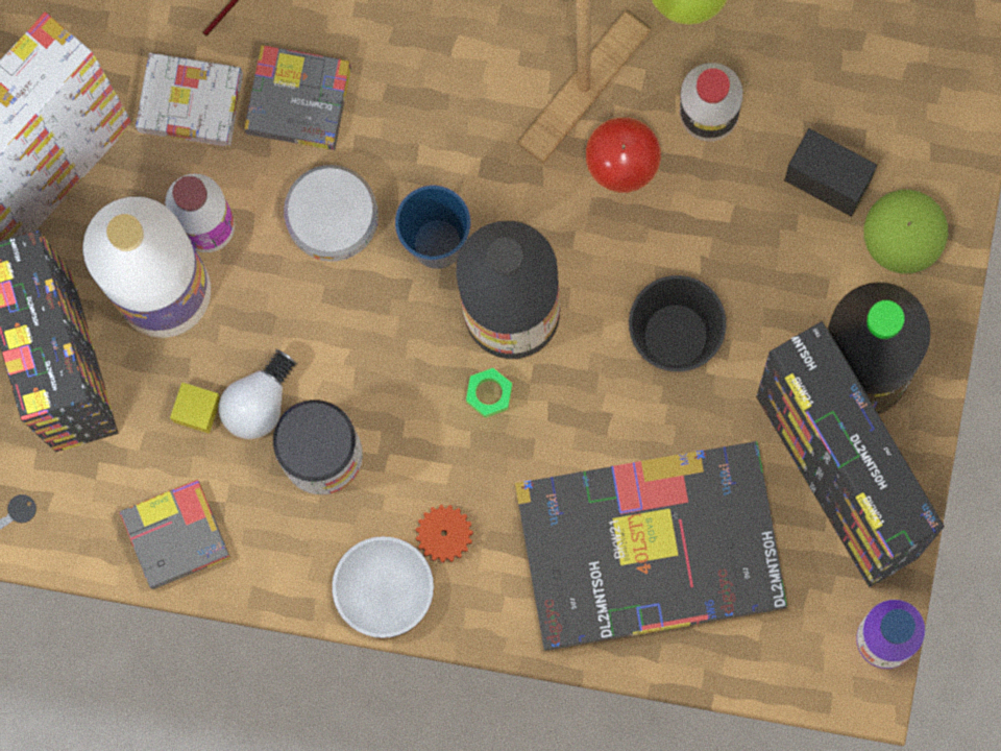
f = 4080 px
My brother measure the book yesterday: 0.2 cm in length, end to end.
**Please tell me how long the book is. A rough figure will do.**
It looks closer to 0.2 m, so I'd double-check that 0.2 cm.

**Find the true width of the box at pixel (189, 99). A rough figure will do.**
0.1 m.

